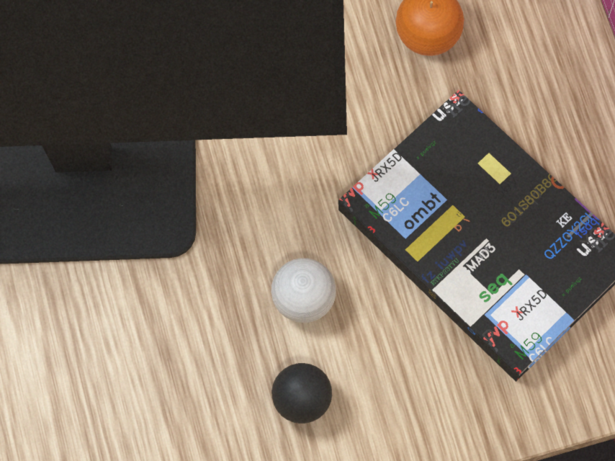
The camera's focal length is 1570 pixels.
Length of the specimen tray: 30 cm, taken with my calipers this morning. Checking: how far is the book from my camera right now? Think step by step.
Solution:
Real span: about 24.6 cm
Edge pixels: (398, 145), (578, 320)
Span in pixels = sqrt((578 - 398)^2 + (320 - 145)^2) = 251 px
Depth = focal length * real span / span in pixels = 1570 * 24.6 / 251 = 153.9 cm
